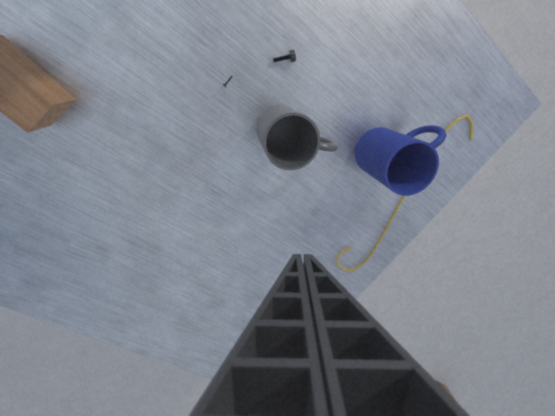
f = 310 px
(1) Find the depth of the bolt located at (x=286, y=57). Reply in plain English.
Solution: 394 mm from the camera.
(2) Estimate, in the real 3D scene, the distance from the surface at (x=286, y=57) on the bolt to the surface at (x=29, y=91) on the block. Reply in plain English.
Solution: Around 293 mm.
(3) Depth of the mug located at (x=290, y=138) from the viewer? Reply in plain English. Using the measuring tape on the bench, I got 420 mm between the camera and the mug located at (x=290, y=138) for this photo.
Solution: Based on your figure, 420 mm.
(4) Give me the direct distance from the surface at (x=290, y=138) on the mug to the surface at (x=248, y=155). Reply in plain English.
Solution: It comes to 62 mm.
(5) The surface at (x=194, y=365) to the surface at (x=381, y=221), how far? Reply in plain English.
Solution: Straight line: 427 mm.
